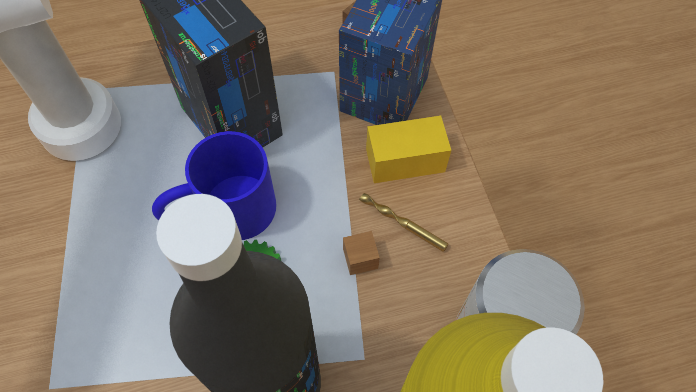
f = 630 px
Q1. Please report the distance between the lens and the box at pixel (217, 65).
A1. 479 millimetres.

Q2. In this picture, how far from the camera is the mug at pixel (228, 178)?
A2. 590 millimetres.

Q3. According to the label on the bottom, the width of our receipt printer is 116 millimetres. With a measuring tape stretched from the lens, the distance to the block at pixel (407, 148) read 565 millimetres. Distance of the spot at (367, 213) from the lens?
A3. 580 millimetres.

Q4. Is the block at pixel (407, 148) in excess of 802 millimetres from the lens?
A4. No.

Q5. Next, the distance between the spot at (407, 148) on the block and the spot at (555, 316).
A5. 206 millimetres.

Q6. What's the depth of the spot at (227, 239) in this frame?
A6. 240 millimetres.

